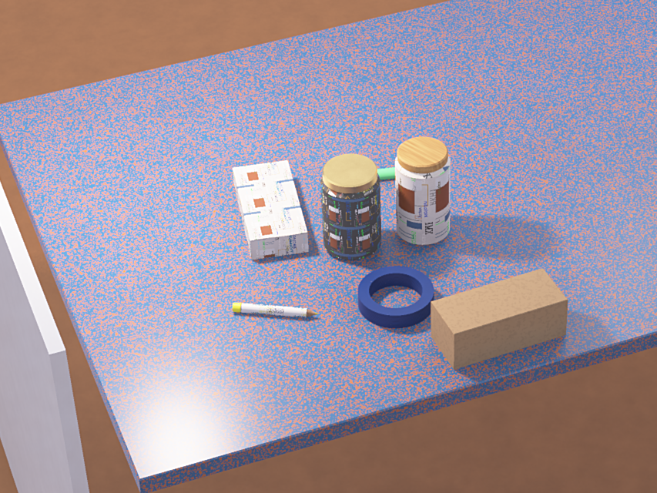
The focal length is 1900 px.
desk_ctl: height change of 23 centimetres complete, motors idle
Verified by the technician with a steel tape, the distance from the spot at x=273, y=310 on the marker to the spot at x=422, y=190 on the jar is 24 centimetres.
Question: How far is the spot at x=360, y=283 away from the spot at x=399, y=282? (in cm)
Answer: 5 centimetres

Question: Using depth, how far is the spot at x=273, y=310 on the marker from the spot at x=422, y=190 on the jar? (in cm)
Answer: 24 centimetres

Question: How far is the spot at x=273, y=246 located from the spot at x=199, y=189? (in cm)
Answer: 18 centimetres

